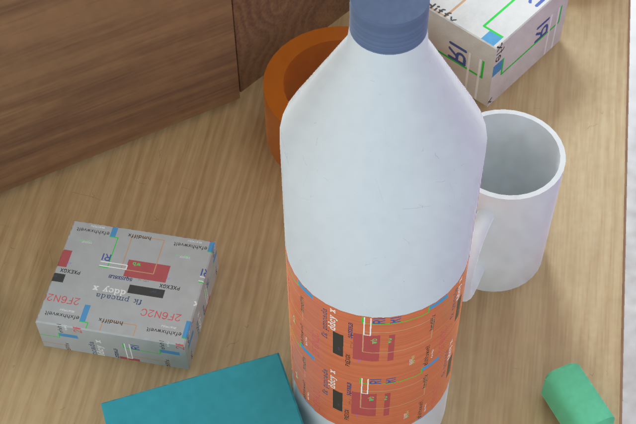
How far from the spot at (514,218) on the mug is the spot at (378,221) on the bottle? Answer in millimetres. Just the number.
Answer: 209
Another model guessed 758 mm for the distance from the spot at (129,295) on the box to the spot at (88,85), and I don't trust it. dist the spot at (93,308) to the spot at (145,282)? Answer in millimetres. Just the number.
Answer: 34
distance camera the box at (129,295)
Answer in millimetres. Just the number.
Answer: 712
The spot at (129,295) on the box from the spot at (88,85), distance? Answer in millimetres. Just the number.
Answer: 139
